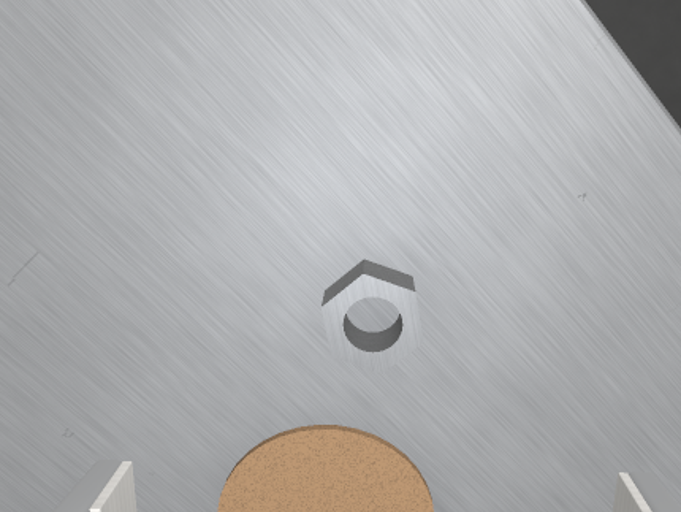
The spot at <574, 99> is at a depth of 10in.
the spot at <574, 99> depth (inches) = 10
